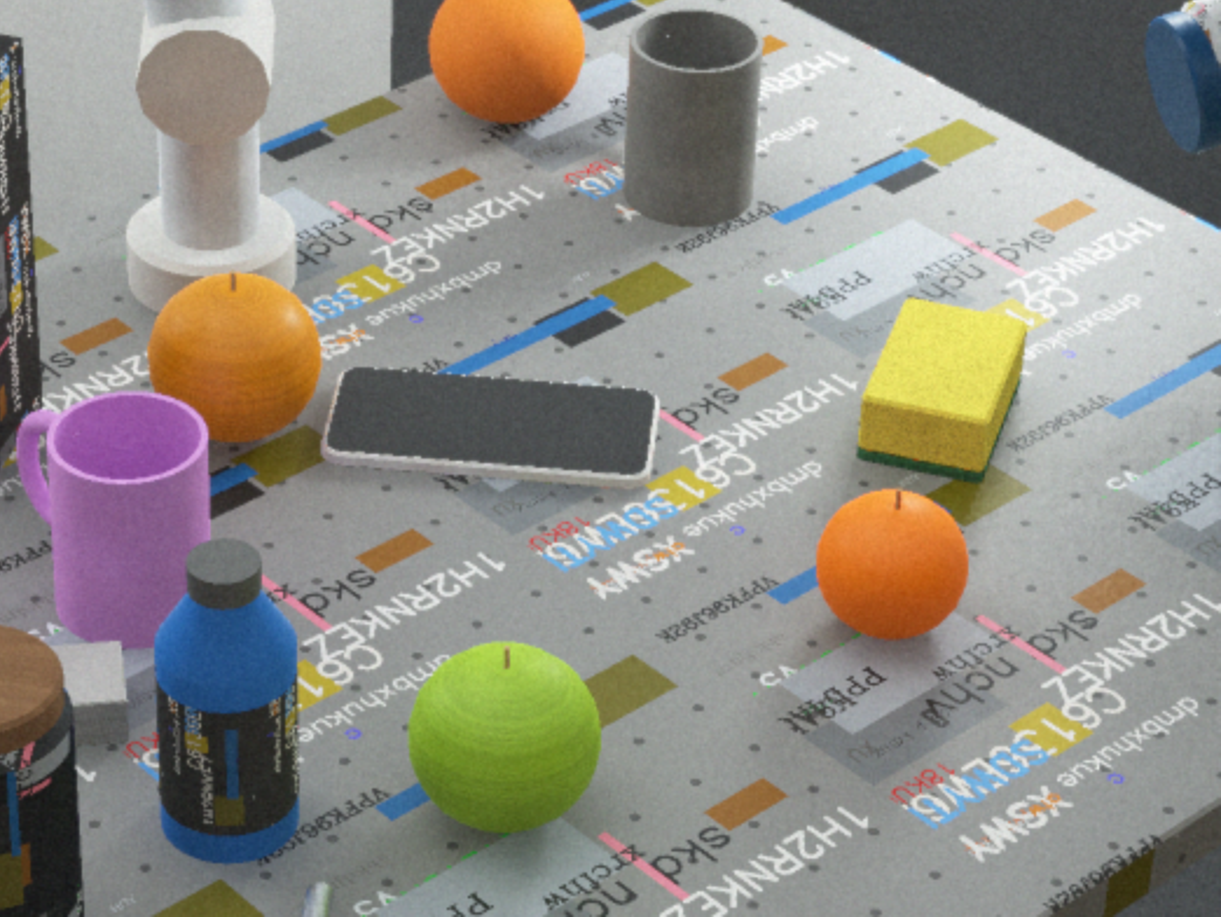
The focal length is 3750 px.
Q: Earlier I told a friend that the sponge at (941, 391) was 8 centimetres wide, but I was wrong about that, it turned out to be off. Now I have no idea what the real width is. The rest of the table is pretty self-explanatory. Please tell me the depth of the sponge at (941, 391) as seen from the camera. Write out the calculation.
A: Physical size ≈ 6.8 cm
Opposite edges: (873, 376), (1011, 403)
Size in the image = √((1011 - 873)² + (403 - 376)²) = 141 px
Depth = focal length · physical size / size in the image = 3750 · 6.8 / 141 = 180.9 cm
